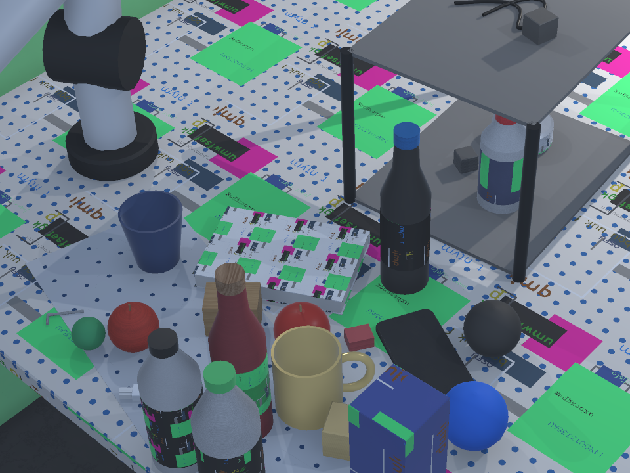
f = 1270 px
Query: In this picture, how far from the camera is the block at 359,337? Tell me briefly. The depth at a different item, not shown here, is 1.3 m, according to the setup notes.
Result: Depth: 1.5 m.
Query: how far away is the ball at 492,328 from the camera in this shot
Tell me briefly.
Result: About 1.4 m.
